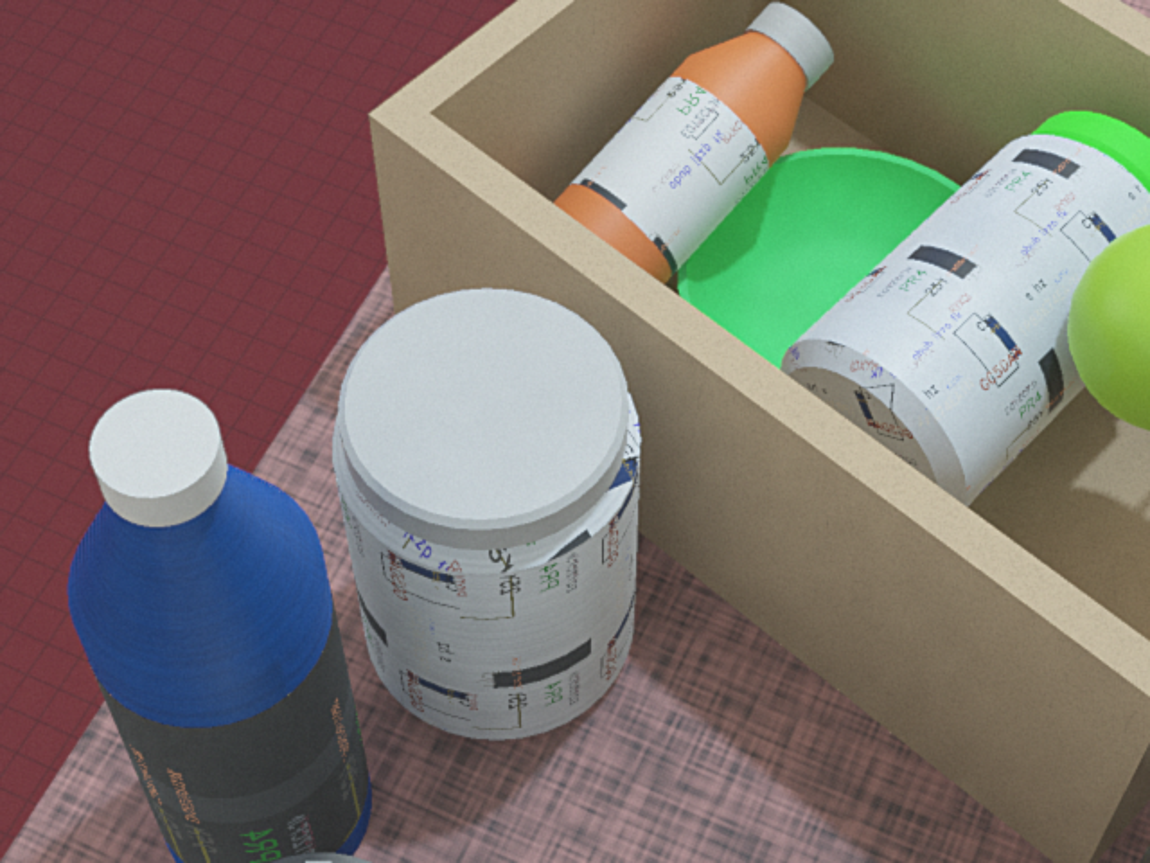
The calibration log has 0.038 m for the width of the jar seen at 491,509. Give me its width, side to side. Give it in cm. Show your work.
Physical size = 3.8 cm (as stated)
So the width is 3.8 cm.
